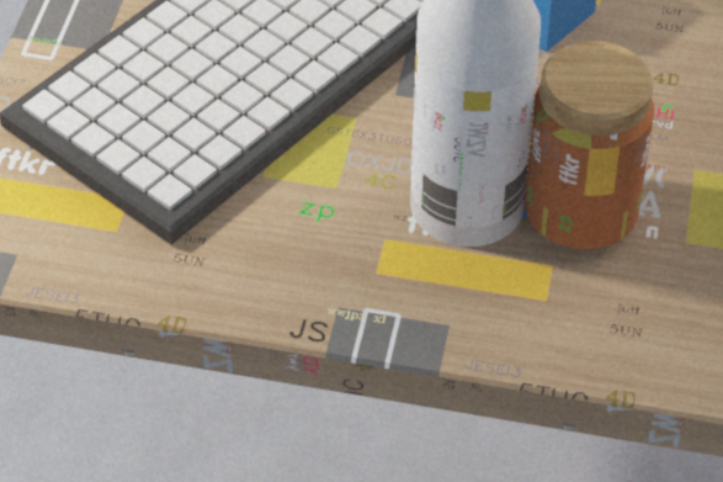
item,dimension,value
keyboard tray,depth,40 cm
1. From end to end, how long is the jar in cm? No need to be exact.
11 cm
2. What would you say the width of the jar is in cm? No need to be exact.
6 cm
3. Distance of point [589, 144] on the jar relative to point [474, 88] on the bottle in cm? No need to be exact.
7 cm
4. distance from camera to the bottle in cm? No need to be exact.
104 cm
